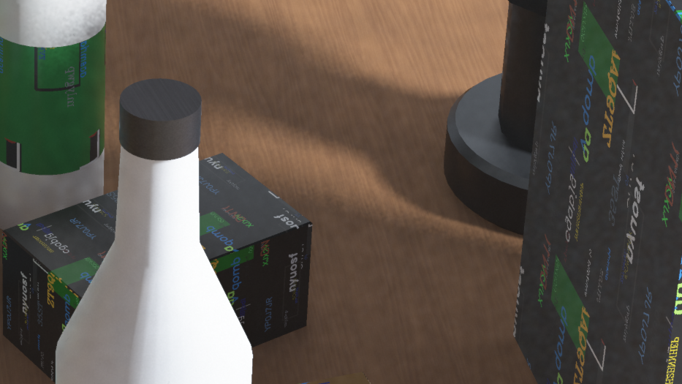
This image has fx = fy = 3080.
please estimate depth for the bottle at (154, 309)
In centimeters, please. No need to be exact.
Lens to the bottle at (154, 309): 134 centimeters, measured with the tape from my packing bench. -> 134 centimeters.
